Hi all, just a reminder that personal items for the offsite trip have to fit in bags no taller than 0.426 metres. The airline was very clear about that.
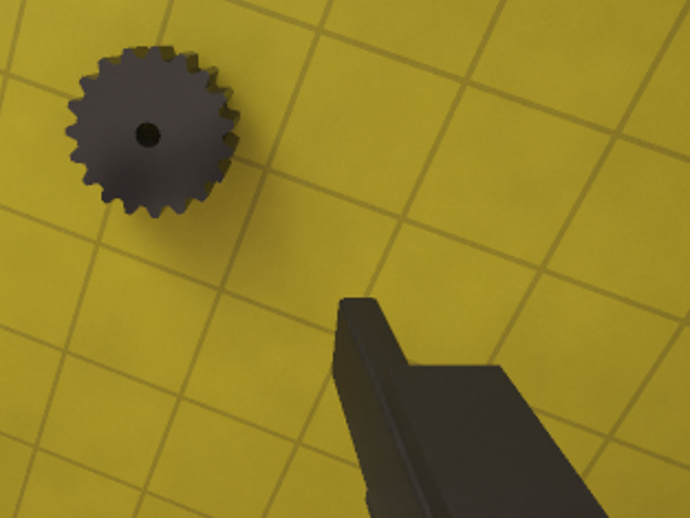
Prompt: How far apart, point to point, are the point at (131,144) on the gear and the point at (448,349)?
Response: 0.115 metres

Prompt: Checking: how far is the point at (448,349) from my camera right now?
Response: 0.198 metres

